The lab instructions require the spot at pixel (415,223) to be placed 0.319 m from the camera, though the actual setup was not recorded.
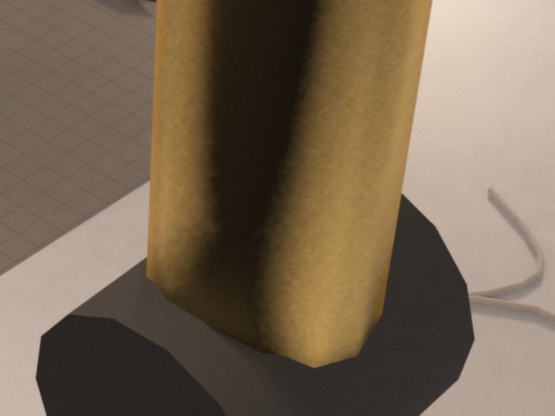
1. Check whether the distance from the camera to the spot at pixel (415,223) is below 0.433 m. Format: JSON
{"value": false}
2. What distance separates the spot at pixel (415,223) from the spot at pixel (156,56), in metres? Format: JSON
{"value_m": 0.116}
